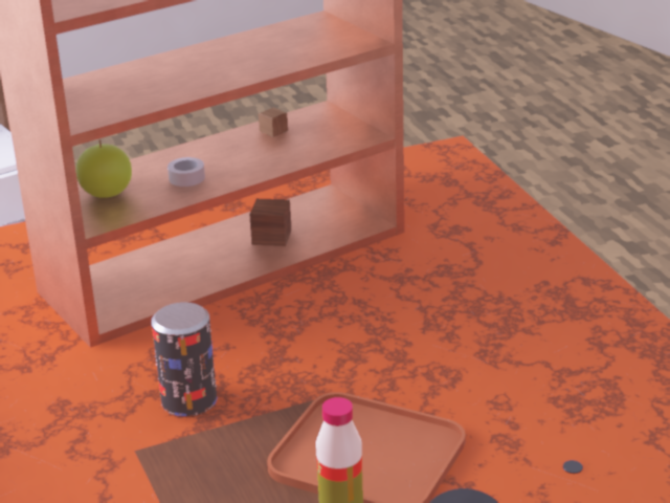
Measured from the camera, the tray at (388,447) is 5 ft away.
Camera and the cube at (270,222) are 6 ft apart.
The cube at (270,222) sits 6 ft from the camera.
